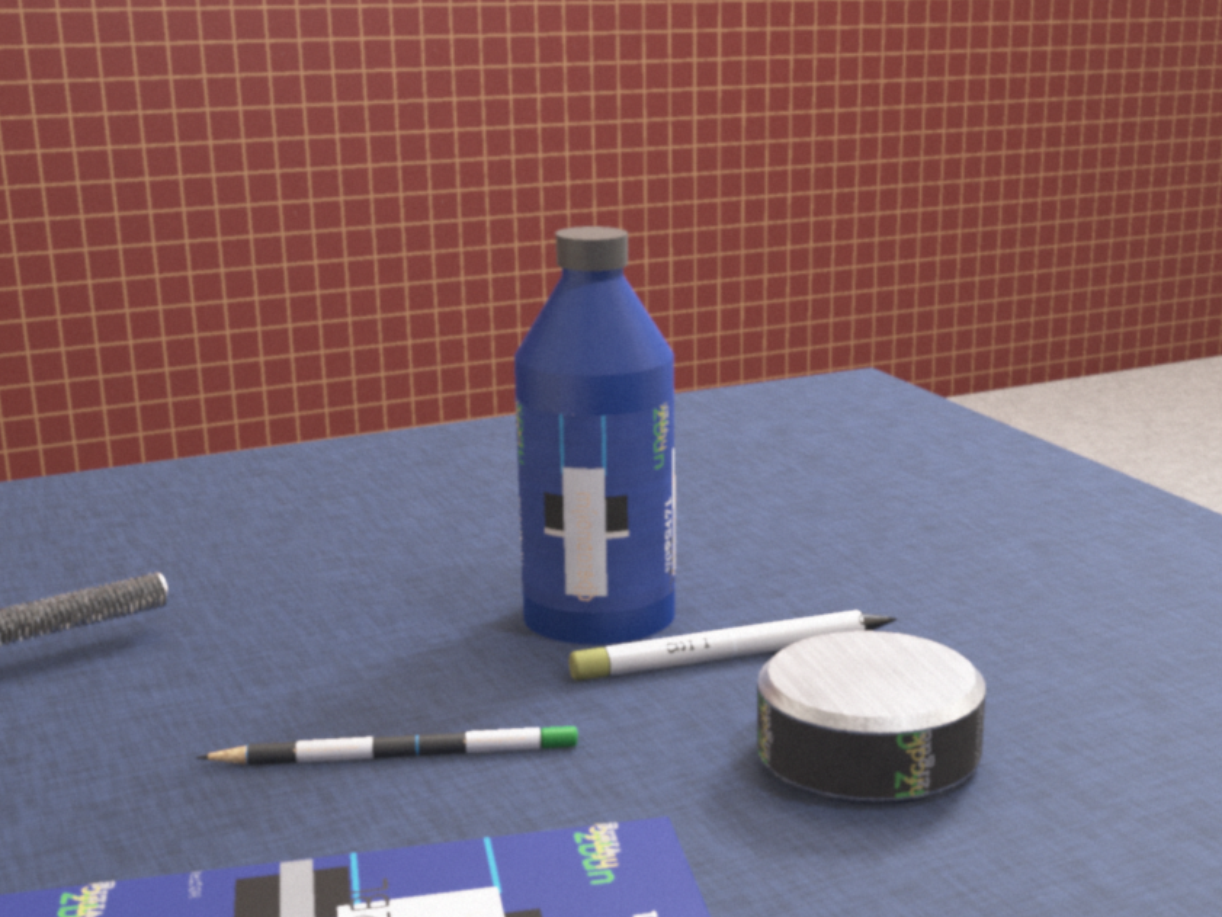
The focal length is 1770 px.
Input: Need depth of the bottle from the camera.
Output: Approx. 73.7 cm.
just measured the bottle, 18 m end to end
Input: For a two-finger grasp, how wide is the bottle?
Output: Approx. 6.6 cm.
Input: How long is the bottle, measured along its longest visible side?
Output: About 17.8 cm, going by the photo. Is 18 m a typo?
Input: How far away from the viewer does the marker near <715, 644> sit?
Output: Approx. 74.6 cm.
